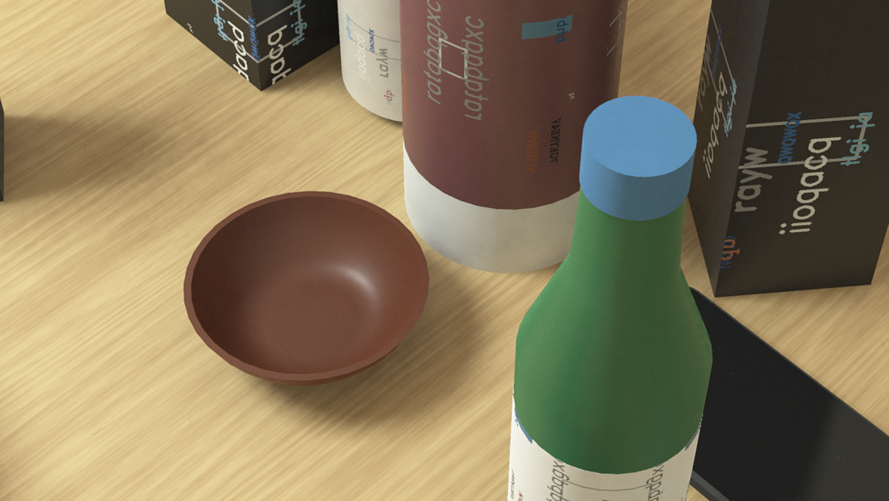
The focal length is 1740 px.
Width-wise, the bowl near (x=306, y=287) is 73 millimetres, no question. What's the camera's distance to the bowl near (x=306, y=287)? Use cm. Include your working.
Real size = 7.3 cm (given)
Edge pixels: (183, 288), (428, 288)
Size in pixels = 428 - 183 = 245 px
Distance from the camera = focal length * real size / size in pixels = 1740 * 7.3 / 245 = 51.8 cm
